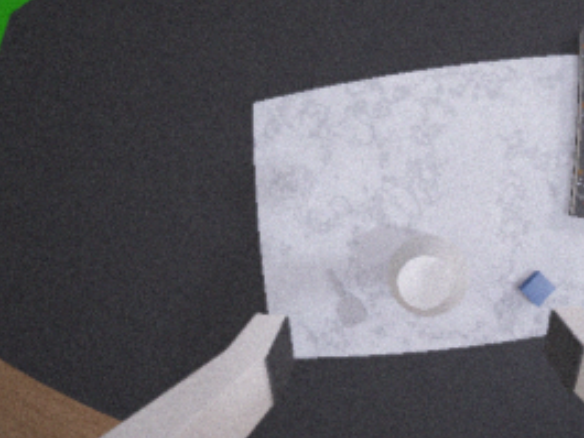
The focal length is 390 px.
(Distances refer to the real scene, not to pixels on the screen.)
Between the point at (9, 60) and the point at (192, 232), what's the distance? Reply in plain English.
About 70.1 centimetres.
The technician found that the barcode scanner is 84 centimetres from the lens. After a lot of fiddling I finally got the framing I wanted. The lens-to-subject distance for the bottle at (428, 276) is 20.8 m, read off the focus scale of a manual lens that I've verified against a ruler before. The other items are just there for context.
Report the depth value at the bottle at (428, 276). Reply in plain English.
It looks closer to 20.8 centimetres, so I'd double-check that 20.8 m.
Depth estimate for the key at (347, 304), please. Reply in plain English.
About 36.5 centimetres.
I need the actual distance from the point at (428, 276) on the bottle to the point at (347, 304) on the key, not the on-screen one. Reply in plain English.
~16.7 centimetres
